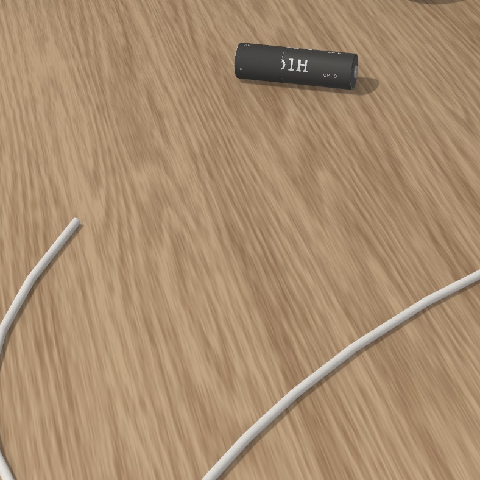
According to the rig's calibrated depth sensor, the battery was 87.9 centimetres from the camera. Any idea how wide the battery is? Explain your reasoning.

Depth = 87.9 cm (your figure)
Edge pixels: (294, 83), (298, 48)
Size in pixels = √((298 − 294)² + (83 − 48)²) = 35 px
Focal length ≈ 1160 px
Real size = depth × size in pixels ÷ focal length = 87.9 × 35 ÷ 1160 = 2.7 cm
